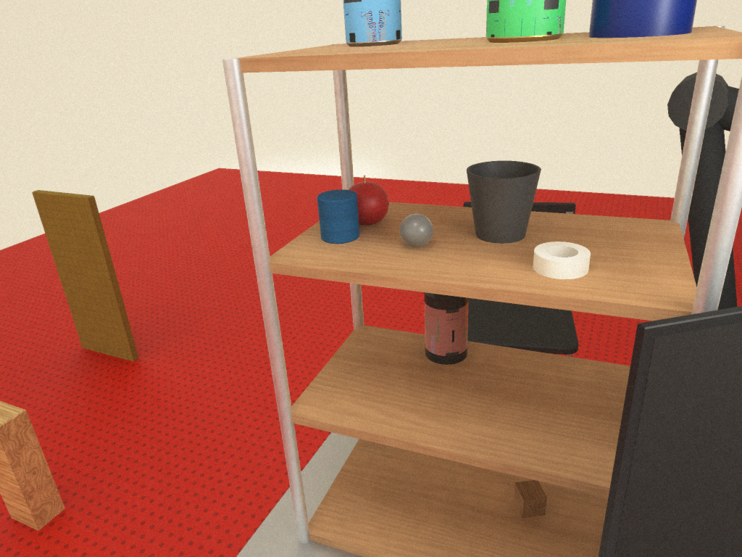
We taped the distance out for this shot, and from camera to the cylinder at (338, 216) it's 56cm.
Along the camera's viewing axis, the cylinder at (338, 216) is 56cm out.
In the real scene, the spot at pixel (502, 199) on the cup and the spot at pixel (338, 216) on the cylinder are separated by 16cm, point to point.
